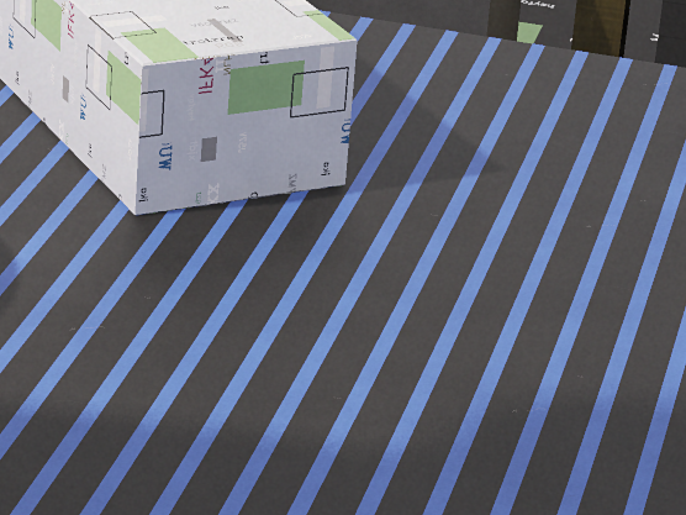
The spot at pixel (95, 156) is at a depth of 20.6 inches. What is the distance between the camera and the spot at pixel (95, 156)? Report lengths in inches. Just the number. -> 20.6
